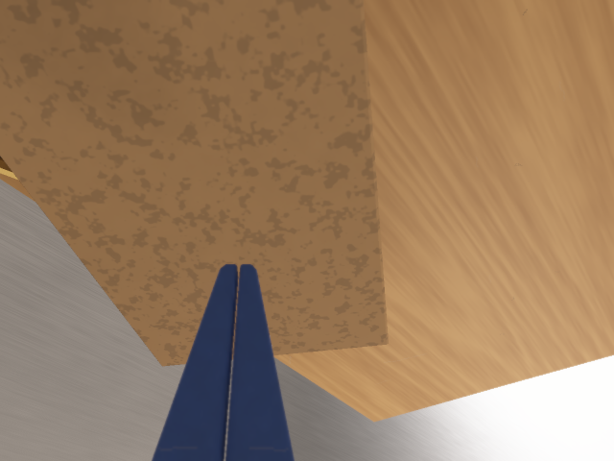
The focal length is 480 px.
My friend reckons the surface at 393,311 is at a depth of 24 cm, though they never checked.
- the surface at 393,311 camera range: 26.8 cm
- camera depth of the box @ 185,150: 12.3 cm
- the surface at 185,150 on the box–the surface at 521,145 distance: 13.2 cm
